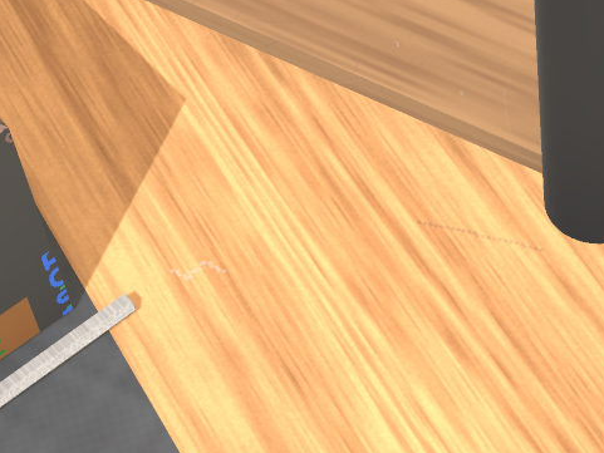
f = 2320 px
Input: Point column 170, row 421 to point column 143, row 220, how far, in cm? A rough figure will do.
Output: 4
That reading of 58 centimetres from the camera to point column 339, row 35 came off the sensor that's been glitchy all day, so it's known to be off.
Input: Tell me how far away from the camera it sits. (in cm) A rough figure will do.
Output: 41
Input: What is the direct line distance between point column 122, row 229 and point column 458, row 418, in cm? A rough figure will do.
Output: 7
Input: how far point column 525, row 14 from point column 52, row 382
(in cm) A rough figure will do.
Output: 10
